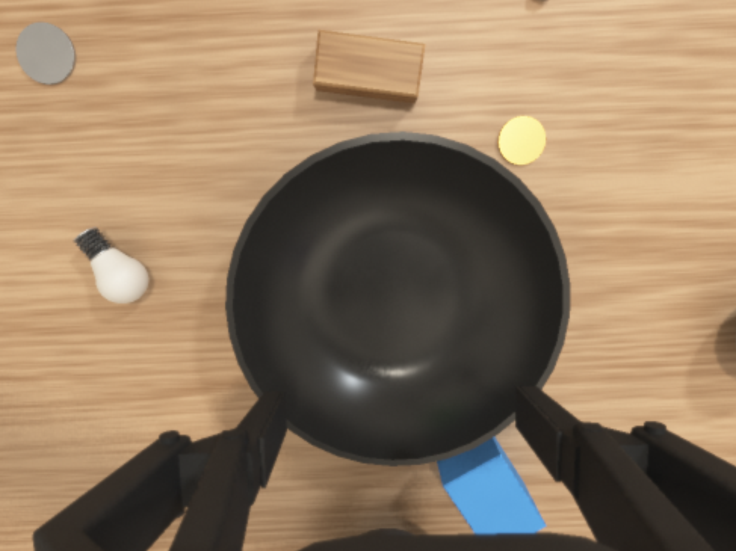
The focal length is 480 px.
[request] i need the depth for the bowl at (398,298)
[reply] 0.23 m
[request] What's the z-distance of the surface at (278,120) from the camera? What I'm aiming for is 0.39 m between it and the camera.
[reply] 0.22 m
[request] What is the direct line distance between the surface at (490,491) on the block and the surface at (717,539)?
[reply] 0.13 m
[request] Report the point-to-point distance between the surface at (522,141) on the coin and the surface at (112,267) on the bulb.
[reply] 0.19 m
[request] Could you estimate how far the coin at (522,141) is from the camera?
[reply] 0.22 m
